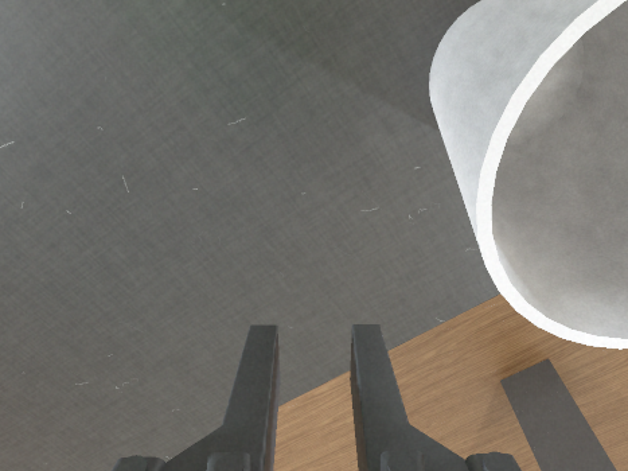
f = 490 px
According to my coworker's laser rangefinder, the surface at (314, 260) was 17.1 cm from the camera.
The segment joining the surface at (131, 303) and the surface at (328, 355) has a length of 7.7 cm.
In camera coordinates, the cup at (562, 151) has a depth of 13.6 cm.
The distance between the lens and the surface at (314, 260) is 17.1 cm.
